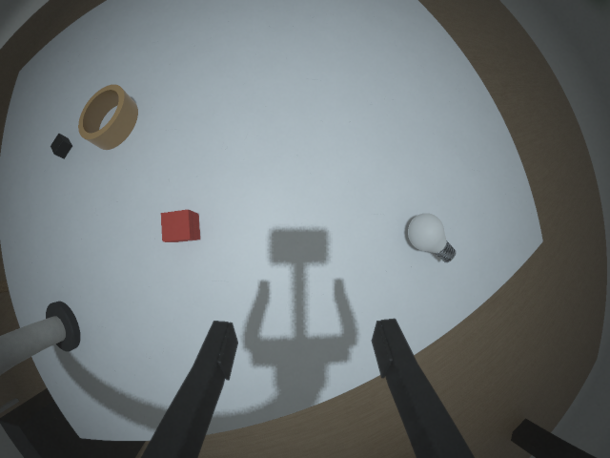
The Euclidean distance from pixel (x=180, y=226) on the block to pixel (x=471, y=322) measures 1.39m.
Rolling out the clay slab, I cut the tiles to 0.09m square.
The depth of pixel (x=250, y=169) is 0.31m.
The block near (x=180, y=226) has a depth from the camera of 0.25m.
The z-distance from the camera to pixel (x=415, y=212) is 0.33m.
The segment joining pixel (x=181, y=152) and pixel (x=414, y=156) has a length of 0.35m.
